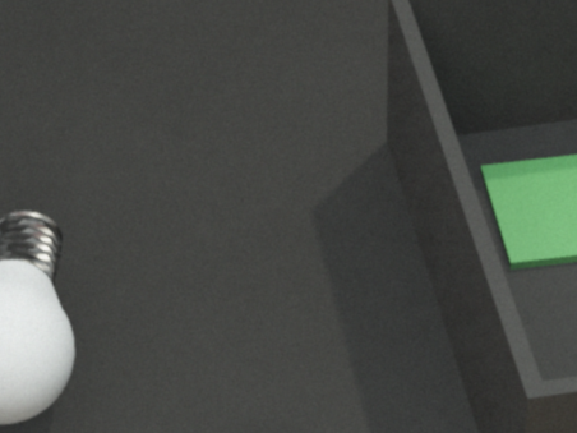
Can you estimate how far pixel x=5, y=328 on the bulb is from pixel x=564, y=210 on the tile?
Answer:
221 mm
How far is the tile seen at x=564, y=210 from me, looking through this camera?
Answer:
797 mm
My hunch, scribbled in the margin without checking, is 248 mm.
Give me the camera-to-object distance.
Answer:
797 mm
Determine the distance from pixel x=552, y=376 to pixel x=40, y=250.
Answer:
184 mm
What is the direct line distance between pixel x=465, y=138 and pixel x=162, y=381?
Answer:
165 mm
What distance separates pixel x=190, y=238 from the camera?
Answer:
800 mm
